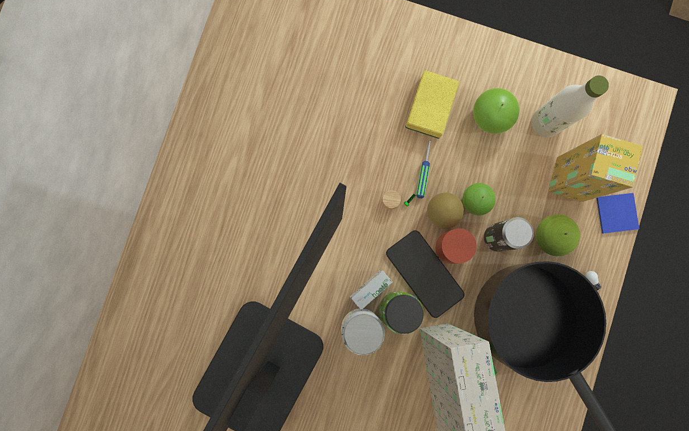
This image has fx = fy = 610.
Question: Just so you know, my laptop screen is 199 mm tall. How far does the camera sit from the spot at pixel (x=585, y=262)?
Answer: 1136 mm

